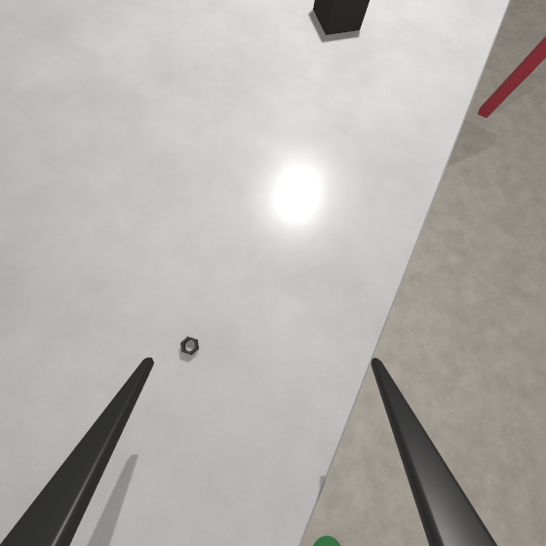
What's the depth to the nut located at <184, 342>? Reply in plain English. Looks like 17.3 cm.
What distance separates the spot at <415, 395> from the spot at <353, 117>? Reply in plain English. Estimated: 95.8 cm.
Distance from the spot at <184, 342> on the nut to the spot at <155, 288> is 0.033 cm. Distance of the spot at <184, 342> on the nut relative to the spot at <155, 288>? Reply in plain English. That 0.033 cm doesn't fit this picture. I'd estimate 4.2 cm.
